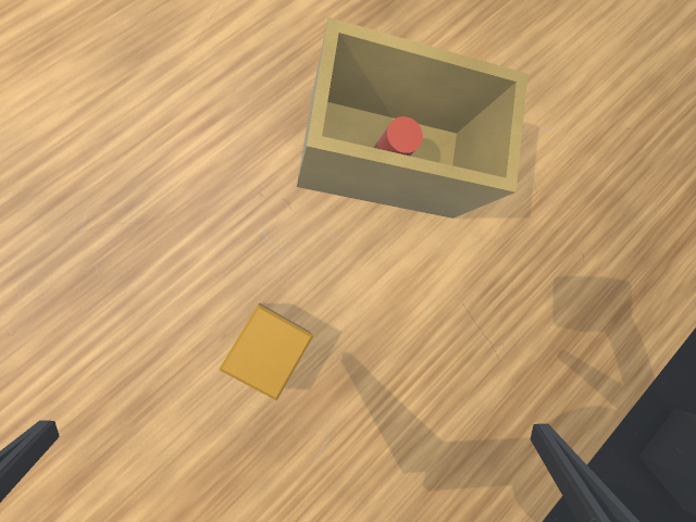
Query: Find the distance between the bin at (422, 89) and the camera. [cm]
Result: 21 centimeters
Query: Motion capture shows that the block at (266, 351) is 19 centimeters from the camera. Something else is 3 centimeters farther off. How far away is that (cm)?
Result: 22 centimeters
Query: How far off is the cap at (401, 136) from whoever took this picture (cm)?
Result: 20.7 centimeters
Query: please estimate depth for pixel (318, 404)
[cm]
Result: 22.1 centimeters
